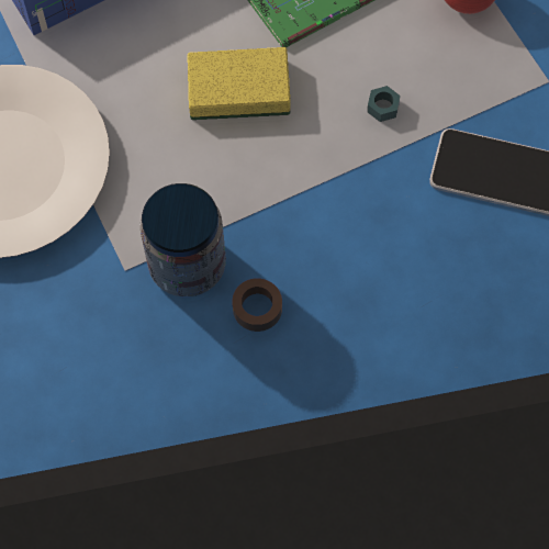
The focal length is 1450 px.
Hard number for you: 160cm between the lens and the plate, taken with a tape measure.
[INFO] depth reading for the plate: 160cm
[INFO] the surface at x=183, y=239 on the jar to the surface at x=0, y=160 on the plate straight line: 28cm
